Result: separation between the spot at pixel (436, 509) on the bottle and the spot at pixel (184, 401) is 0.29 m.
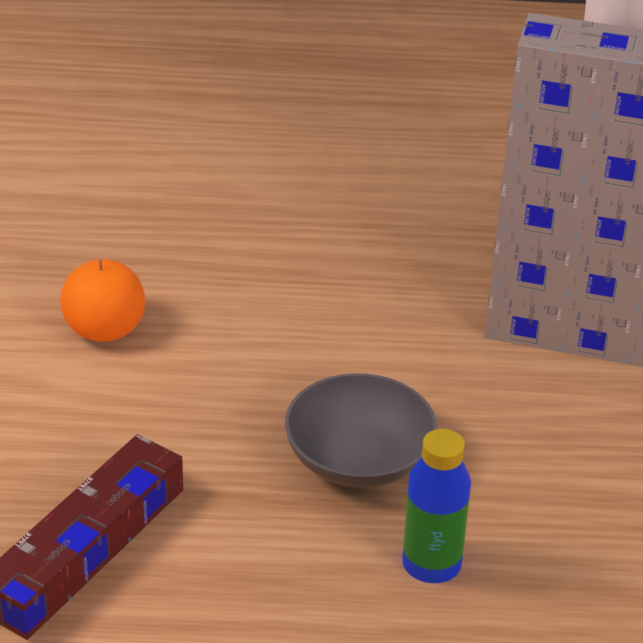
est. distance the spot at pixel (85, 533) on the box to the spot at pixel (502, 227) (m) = 0.44
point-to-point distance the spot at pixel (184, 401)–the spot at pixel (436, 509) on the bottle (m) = 0.29
